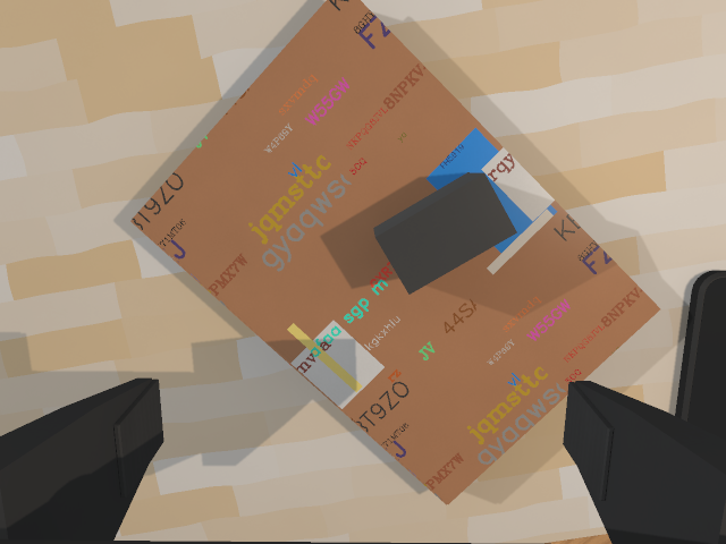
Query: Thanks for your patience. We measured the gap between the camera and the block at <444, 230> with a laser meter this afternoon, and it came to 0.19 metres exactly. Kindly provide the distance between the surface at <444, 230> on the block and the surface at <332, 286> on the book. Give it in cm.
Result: 5.6
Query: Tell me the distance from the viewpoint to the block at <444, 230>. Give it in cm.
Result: 19
